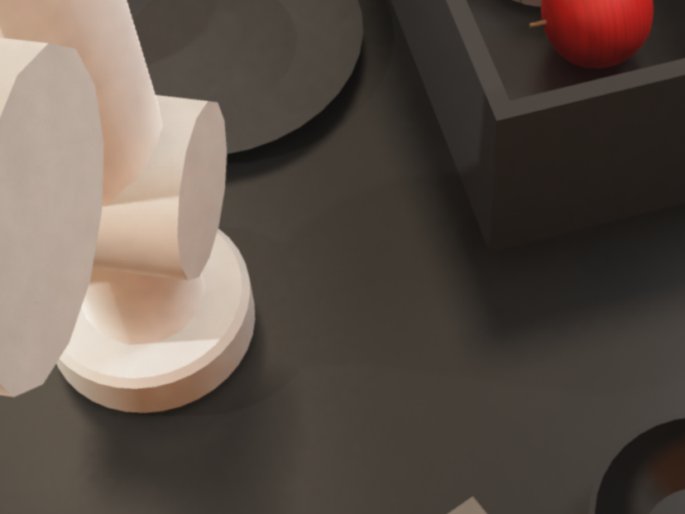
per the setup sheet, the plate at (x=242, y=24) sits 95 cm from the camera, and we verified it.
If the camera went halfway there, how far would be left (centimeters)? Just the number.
47.5
